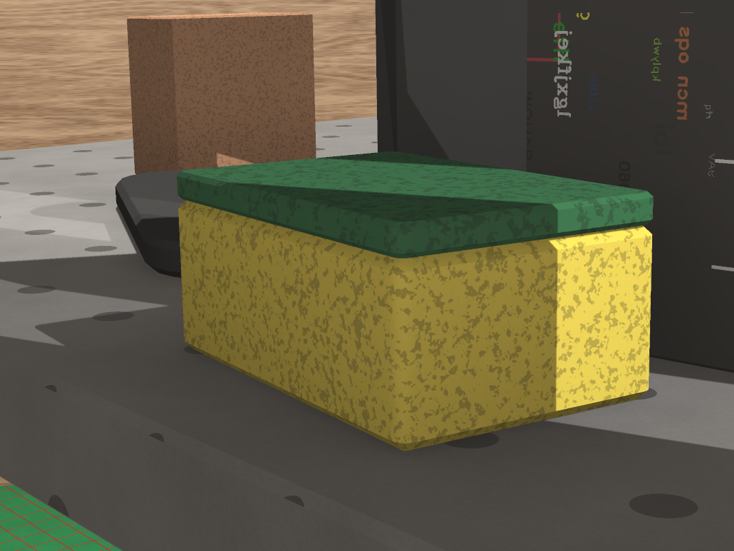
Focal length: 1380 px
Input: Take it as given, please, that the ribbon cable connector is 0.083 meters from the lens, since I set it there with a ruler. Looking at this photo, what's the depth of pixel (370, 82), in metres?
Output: approx. 2.851 meters
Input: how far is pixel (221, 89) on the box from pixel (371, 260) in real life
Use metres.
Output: approx. 0.349 meters
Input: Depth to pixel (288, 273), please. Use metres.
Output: approx. 0.255 meters
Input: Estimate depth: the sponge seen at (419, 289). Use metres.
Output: approx. 0.226 meters
